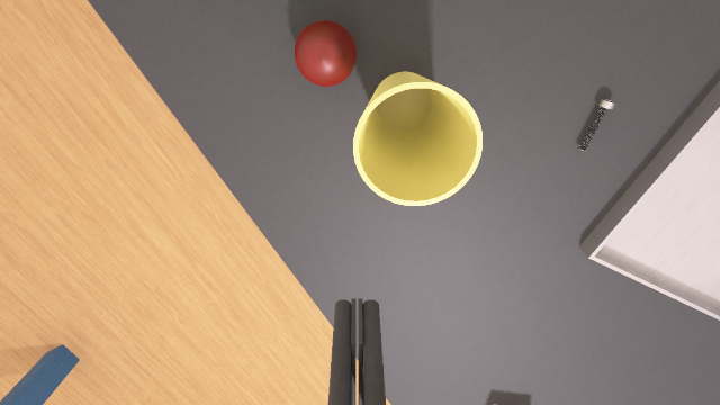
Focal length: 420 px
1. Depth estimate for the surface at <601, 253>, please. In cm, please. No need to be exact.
37
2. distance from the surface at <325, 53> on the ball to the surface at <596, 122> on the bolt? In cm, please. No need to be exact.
21
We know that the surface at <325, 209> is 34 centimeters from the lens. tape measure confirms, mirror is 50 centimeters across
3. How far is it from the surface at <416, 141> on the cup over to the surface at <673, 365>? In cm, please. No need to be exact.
35
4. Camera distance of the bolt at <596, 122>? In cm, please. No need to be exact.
30
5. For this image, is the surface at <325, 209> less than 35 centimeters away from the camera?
Yes
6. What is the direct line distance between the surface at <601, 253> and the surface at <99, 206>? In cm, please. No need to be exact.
130
